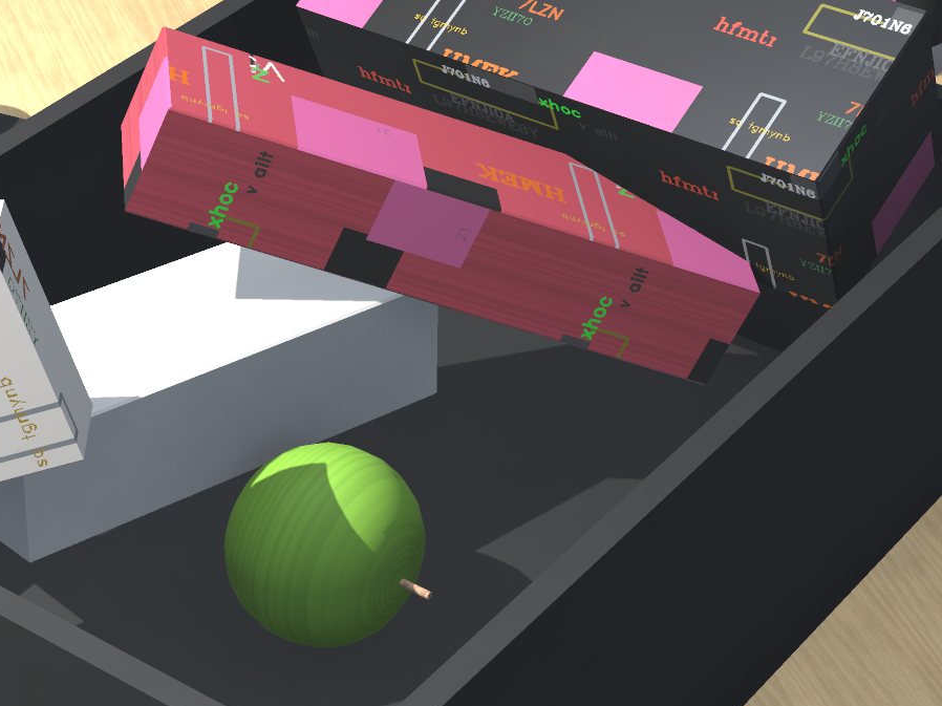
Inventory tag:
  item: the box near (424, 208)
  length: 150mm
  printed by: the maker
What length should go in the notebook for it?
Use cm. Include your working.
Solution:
True span = 15.0 cm (as stated)
Answer: 15.0 cm
